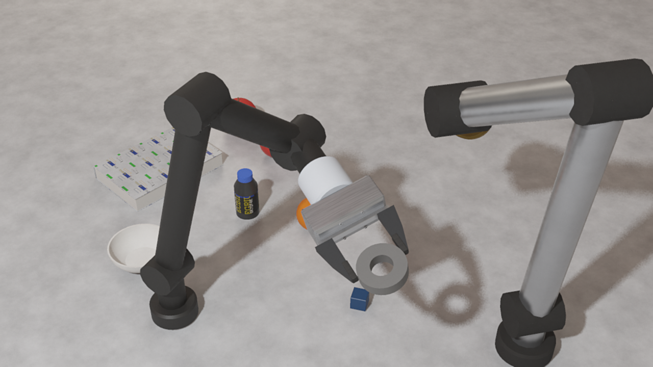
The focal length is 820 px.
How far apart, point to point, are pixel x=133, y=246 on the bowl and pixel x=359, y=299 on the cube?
17.7 in
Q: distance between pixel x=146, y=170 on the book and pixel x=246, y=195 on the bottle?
9.8 in
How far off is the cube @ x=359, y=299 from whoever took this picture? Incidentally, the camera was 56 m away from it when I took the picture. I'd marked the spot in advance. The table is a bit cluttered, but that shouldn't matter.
I think there's been a mix-up: it looks like 55.8 in, not 56 m.
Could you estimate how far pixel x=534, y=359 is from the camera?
51.6 in
